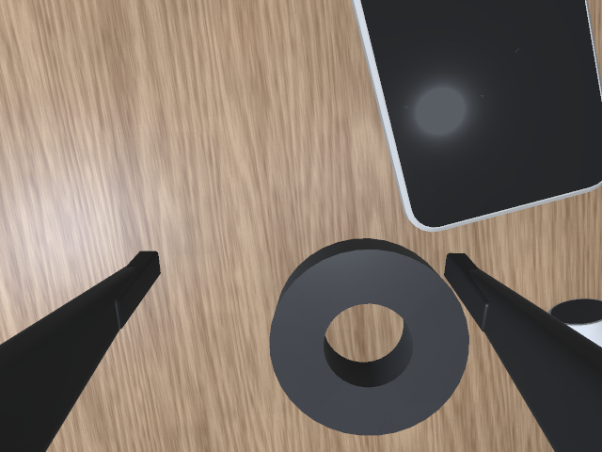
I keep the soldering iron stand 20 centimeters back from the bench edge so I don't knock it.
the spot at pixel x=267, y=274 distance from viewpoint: 17 centimeters.
